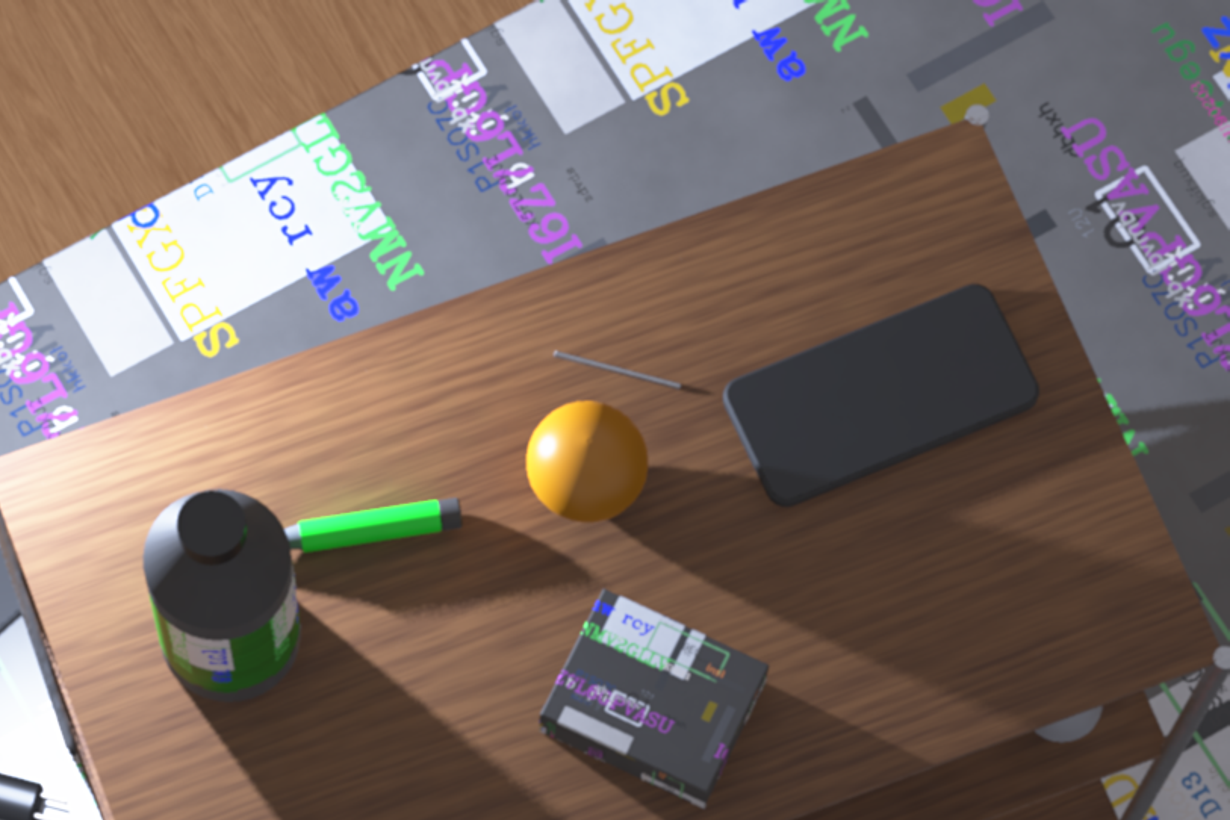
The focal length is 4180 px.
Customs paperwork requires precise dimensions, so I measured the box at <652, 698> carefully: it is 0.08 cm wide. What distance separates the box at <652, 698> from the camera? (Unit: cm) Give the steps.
0.08 cm can't be right, so I'll go by the picture.
Actual size ≈ 8.5 cm
Opposite edges: (569, 658), (737, 736)
Size in pixels = sqrt((737 - 569)^2 + (736 - 658)^2) = 185 px
Depth = focal length * actual size / size in pixels = 4180 * 8.5 / 185 = 192.1 cm
